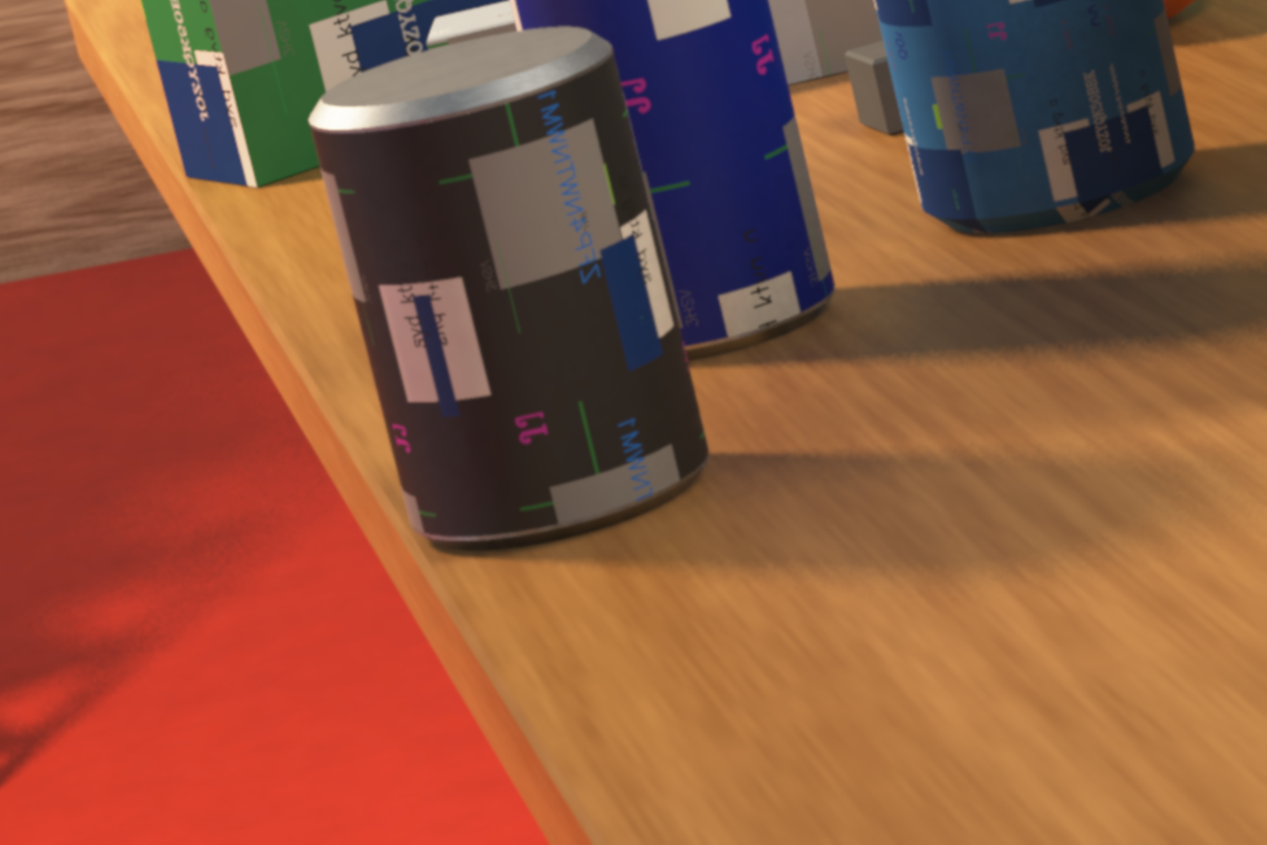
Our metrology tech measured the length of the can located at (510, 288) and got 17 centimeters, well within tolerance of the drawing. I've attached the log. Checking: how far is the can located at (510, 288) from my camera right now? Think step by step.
Actual span = 17.0 cm (as stated)
Edge pixels: (450, 46), (573, 537)
Span in pixels = √((573 - 450)² + (537 - 46)²) = 506 px
Focal length ≈ 5460 px
Distance from the camera = focal length × actual span / span in pixels = 5460 × 17.0 / 506 = 183.4 cm
